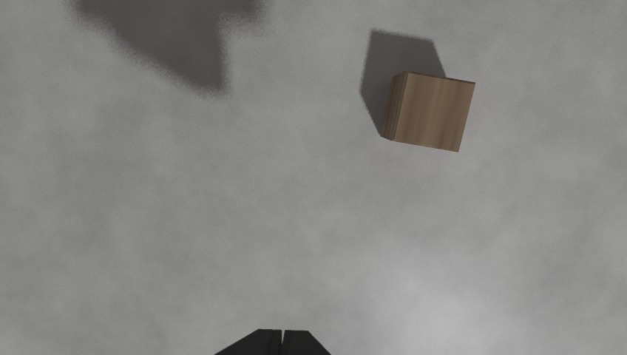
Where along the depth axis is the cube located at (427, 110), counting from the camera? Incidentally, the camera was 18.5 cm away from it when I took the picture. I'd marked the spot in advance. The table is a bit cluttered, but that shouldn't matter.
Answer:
18.5 cm
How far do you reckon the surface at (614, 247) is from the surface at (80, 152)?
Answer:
37.2 cm
